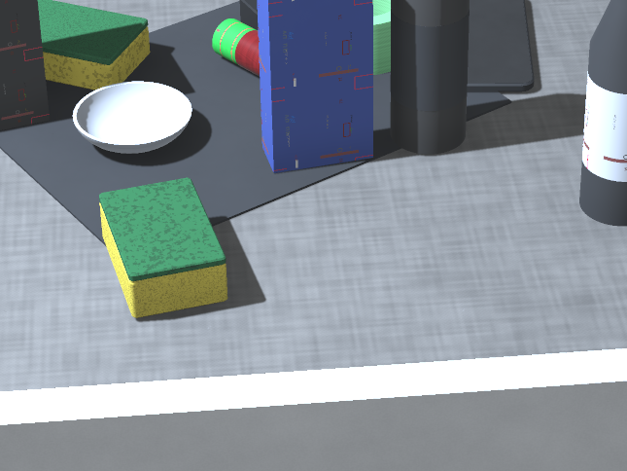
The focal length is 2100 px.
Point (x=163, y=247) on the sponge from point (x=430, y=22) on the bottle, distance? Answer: roughly 27.3 centimeters
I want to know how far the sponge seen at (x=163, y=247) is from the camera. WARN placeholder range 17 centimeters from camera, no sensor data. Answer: roughly 148.7 centimeters
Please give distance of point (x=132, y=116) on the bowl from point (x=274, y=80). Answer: roughly 16.3 centimeters
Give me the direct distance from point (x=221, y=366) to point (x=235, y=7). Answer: roughly 49.4 centimeters
